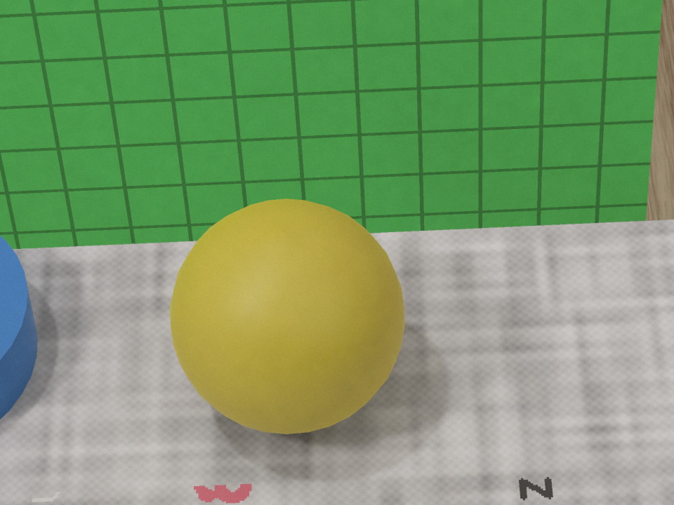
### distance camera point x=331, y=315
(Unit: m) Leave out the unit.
0.563

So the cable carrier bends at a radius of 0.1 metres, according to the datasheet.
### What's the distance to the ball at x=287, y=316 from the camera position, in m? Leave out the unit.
0.56

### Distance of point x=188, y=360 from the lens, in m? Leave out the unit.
0.576

